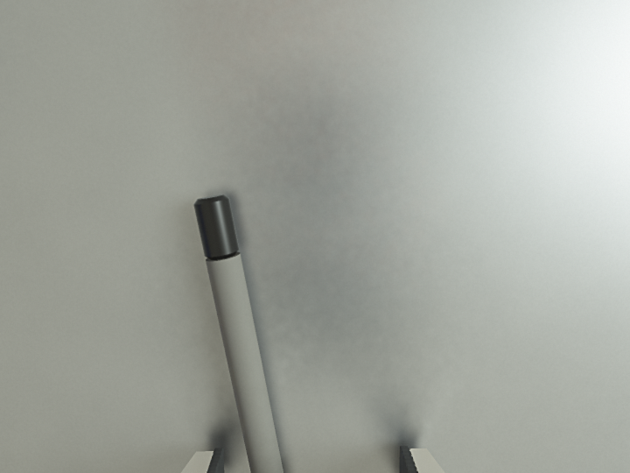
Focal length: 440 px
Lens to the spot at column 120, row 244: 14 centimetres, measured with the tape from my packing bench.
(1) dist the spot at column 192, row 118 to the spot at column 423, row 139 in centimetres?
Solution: 7 centimetres
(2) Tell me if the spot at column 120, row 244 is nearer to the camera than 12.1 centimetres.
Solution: no
